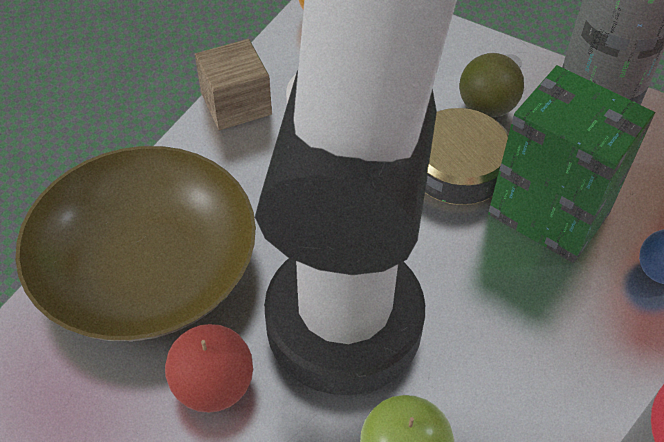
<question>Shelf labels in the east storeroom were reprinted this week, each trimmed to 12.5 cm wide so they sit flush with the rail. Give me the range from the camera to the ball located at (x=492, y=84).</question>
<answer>72.1 cm</answer>
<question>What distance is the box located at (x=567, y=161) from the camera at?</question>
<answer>60 cm</answer>
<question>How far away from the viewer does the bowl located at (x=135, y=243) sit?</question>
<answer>67.5 cm</answer>
